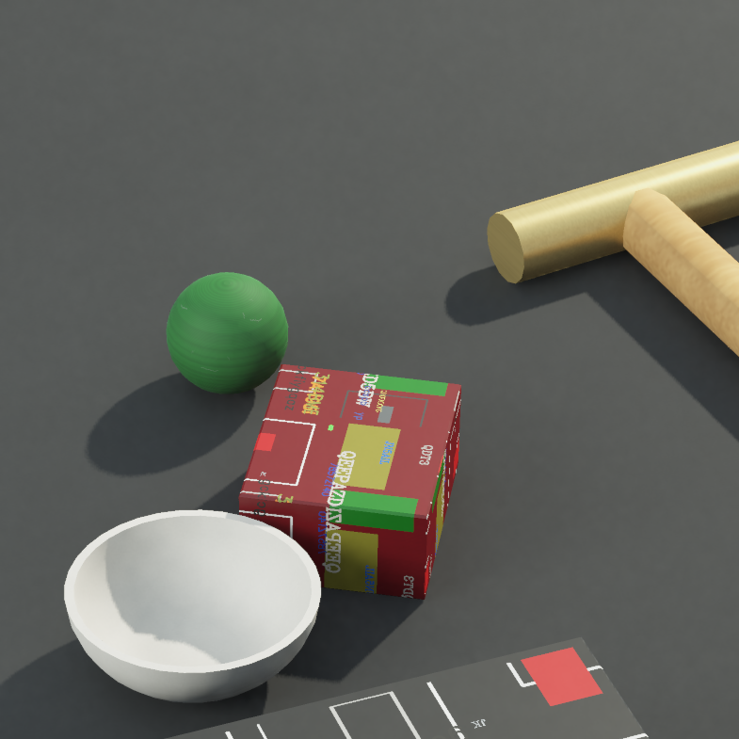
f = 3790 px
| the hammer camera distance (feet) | 4 |
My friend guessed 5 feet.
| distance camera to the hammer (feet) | 4 |
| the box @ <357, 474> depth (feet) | 4 |
